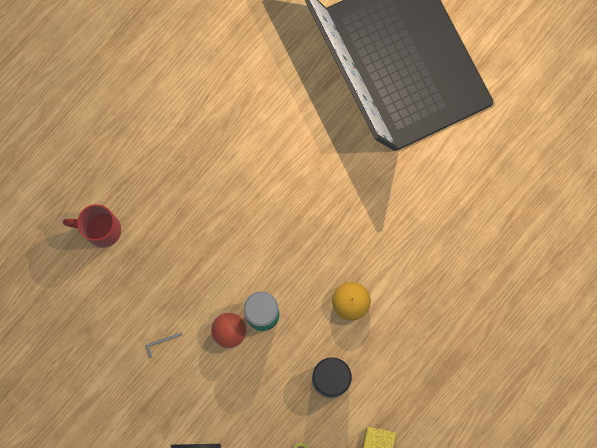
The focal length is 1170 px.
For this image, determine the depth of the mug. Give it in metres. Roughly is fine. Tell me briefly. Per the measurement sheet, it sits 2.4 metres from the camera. That's 2.4 metres.
